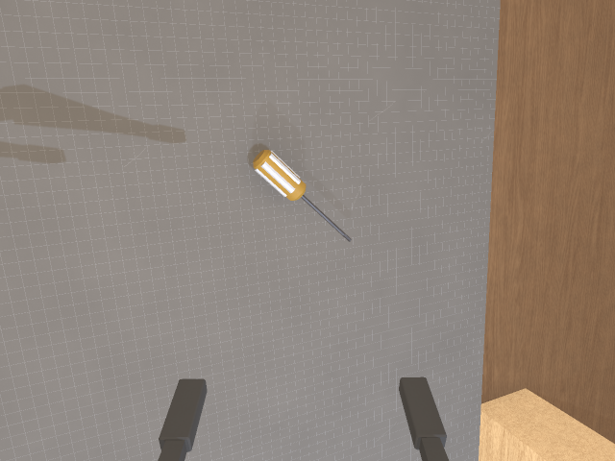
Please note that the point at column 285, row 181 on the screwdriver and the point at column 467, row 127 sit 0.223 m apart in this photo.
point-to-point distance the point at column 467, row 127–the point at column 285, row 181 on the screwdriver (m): 0.223
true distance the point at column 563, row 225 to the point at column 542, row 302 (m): 0.32
